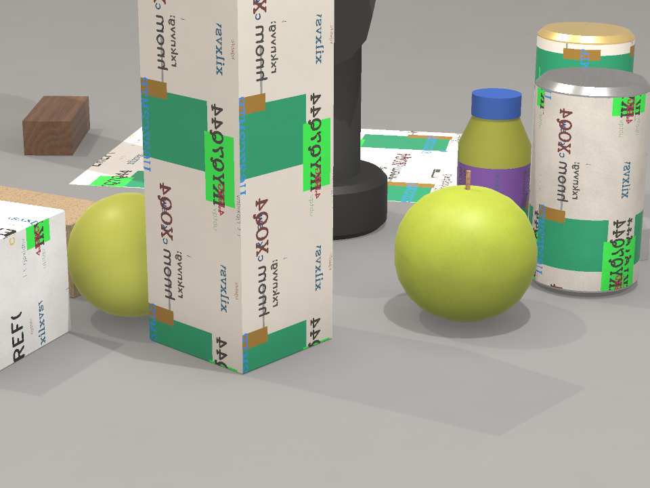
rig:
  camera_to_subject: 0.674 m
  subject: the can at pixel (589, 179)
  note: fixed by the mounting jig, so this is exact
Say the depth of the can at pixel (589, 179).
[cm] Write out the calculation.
Depth = 67.4 cm (given)
No estimate is needed, so the answer is 67.4 cm.
